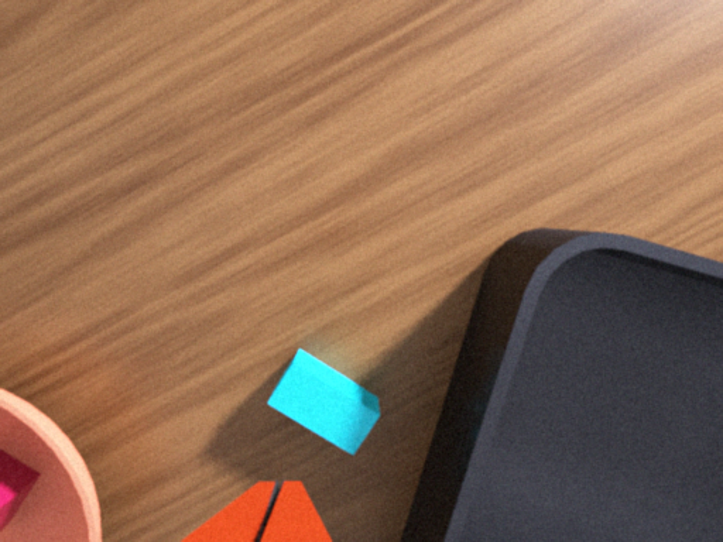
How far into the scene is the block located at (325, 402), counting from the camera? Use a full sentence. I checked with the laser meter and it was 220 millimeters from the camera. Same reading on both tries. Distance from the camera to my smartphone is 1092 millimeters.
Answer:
Relative to the camera, the block located at (325, 402) sits at a depth of 220 millimeters.
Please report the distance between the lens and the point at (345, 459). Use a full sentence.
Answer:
Seen from the camera, the point at (345, 459) lies at a depth of 246 millimeters.
